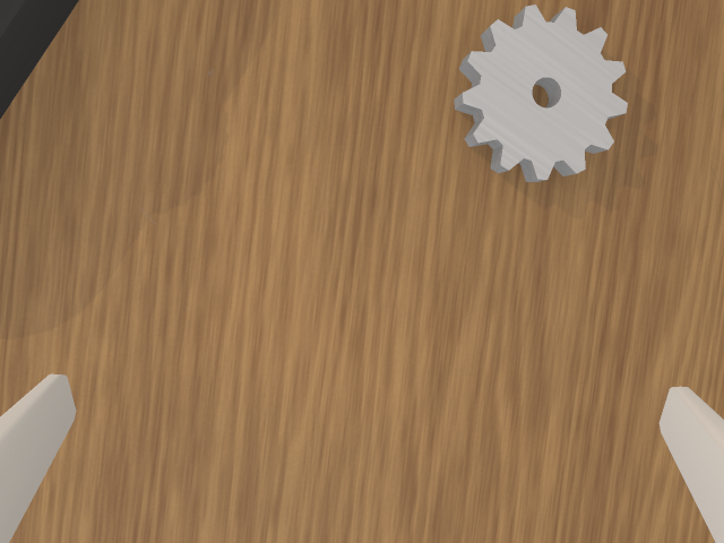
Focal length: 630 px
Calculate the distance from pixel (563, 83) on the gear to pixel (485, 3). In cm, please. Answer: I'd say 2.9 centimeters.
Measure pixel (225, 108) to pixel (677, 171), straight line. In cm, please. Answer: Around 12.1 centimeters, point to point.
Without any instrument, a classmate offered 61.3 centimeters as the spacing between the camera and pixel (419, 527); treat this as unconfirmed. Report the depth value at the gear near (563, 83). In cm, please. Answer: Roughly 16 centimeters from the viewpoint.
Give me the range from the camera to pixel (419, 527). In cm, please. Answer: About 16.9 centimeters from the camera.
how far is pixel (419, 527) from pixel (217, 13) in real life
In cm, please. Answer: I get 14.2 centimeters.
